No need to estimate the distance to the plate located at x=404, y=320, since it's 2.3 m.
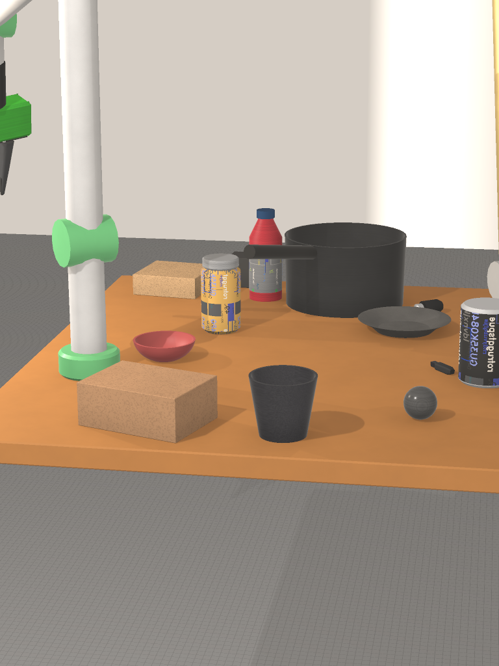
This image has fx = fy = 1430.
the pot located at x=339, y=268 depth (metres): 2.3
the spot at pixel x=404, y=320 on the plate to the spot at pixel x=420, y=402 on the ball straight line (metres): 0.5
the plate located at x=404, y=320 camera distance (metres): 2.3
